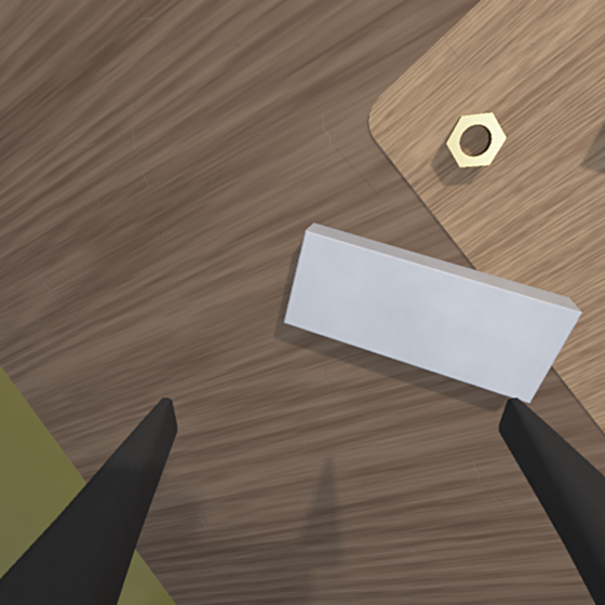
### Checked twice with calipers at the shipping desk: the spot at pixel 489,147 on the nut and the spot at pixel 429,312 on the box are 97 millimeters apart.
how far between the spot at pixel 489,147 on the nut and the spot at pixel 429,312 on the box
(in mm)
97 millimeters

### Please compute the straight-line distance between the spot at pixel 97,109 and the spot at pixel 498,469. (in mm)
~385 millimeters

